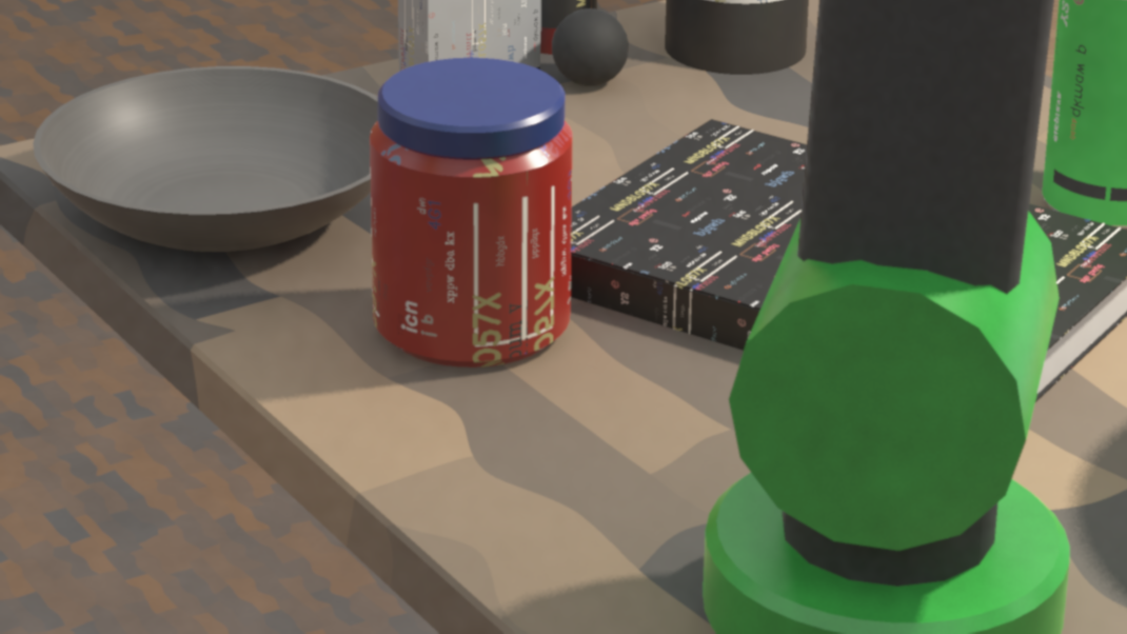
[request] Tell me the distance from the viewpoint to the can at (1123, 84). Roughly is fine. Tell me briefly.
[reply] About 133 centimetres.
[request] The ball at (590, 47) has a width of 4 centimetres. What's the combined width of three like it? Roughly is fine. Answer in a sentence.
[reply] Going by the figure you gave, it's 12 centimetres.
